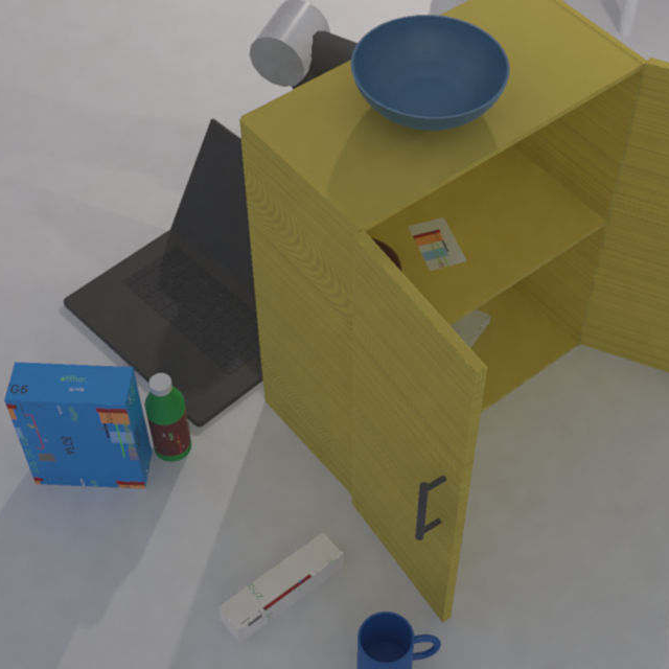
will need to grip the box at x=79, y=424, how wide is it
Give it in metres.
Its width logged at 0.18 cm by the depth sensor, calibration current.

About 0.18 m, going by the photo. Is 0.18 cm a typo?

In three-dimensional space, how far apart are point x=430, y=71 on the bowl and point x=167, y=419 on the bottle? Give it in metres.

approx 0.62 m

